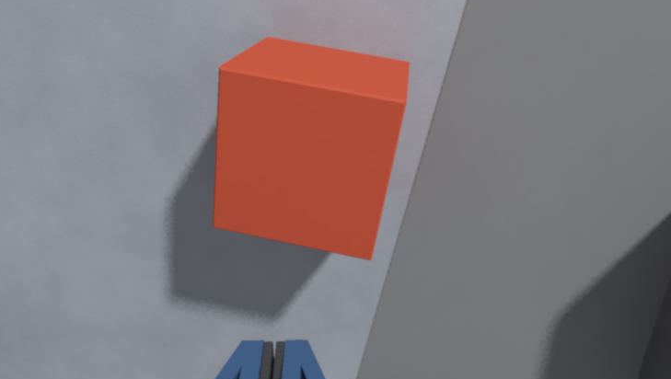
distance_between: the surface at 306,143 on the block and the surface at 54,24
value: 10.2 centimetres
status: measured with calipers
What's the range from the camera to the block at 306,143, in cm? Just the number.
12
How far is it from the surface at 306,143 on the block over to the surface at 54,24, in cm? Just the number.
10.2
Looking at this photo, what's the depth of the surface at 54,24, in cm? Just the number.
16.2
